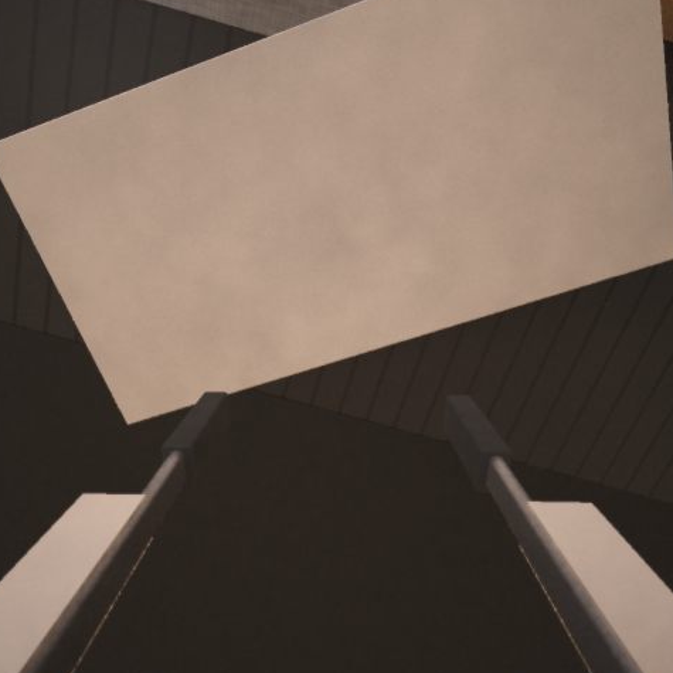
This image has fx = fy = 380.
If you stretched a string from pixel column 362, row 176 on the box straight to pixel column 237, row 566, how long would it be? approx 1.219 metres
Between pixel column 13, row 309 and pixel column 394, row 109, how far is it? Straight line: 0.279 metres.
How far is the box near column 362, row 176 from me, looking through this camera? Maybe 0.155 metres.
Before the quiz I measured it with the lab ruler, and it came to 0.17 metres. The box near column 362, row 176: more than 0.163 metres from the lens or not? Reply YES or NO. YES.
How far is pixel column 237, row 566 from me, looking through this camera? 1.195 metres from the camera.
